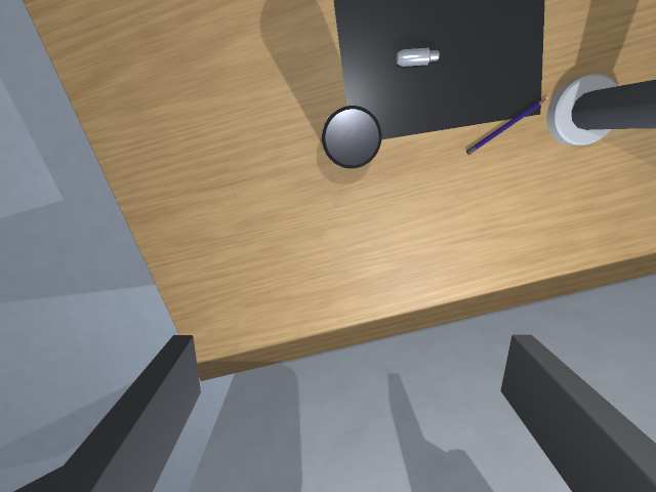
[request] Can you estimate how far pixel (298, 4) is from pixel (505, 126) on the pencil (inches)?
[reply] 12.7
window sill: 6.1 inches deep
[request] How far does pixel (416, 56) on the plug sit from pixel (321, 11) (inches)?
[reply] 5.4
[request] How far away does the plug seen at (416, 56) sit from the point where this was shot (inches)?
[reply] 16.8
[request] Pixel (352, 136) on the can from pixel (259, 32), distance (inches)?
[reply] 8.4
